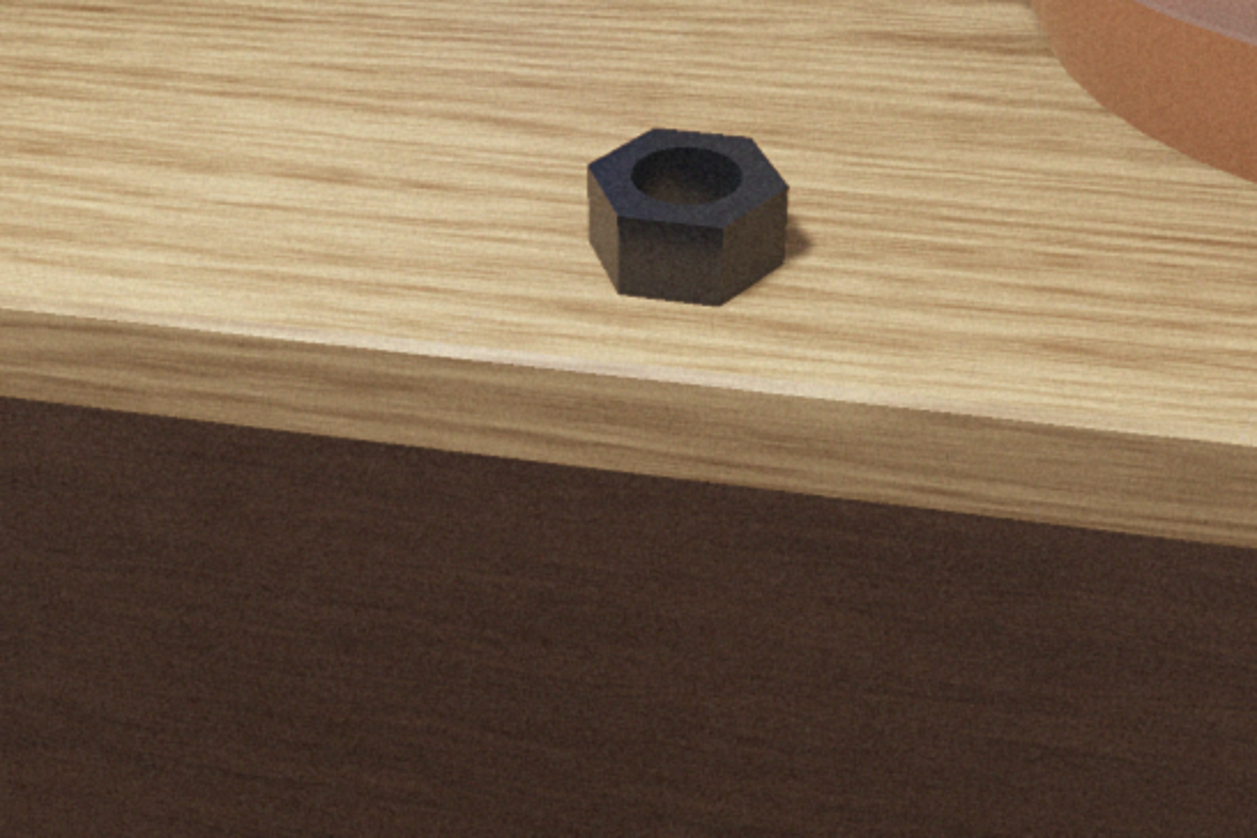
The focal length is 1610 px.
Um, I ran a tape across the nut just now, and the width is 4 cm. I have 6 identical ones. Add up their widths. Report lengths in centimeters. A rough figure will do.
24 cm
